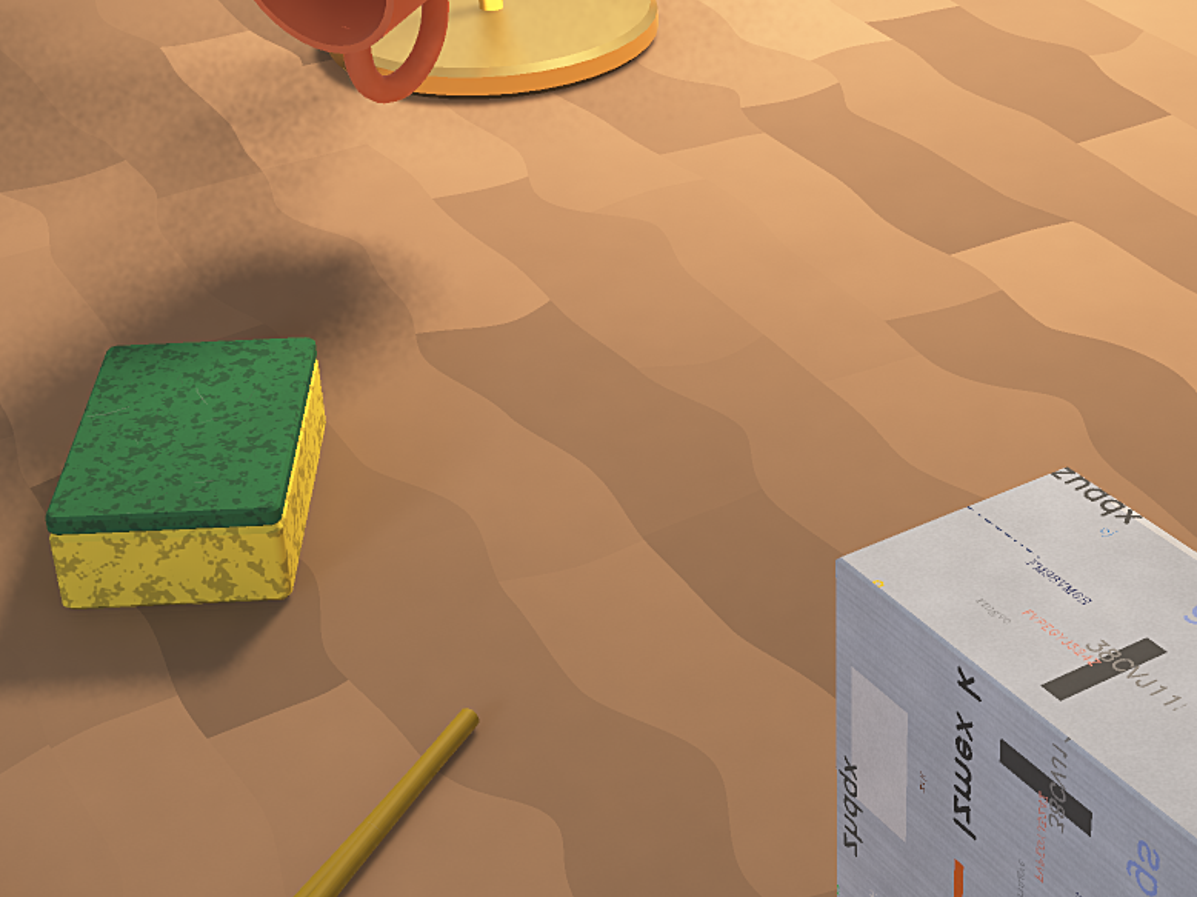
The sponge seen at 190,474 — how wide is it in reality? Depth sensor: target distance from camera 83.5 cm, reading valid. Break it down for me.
Distance from the camera ≈ 83.5 cm (your figure)
Edges: (59, 479), (315, 467)
Apparent size = sqrt((315 - 59)^2 + (479 - 467)^2) = 256 px
Focal length ≈ 2380 px
True size = distance from the camera * apparent size / focal length = 83.5 * 256 / 2380 = 9.0 cm
